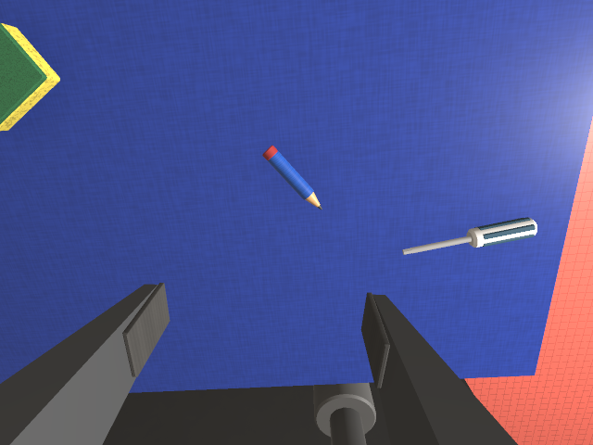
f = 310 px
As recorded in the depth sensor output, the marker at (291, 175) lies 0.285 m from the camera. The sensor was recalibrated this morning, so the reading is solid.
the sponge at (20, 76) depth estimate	0.255 m.
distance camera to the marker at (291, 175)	0.285 m.
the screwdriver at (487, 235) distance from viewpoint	0.293 m.
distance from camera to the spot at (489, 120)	0.277 m.
